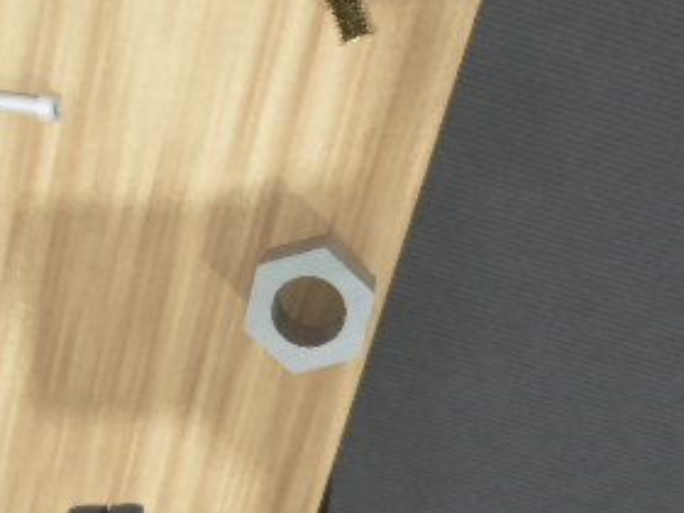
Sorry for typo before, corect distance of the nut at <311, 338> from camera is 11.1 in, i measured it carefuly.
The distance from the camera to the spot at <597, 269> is 45 in.
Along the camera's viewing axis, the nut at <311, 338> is 11.1 in out.
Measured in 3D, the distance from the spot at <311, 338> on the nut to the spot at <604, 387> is 39.4 in.
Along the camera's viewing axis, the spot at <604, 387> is 46.8 in out.
